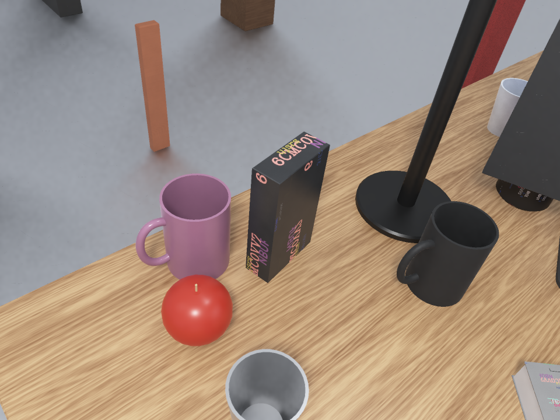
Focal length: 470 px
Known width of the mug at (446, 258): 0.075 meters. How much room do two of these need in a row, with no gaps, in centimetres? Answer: 15
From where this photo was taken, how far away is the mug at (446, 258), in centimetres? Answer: 54.3
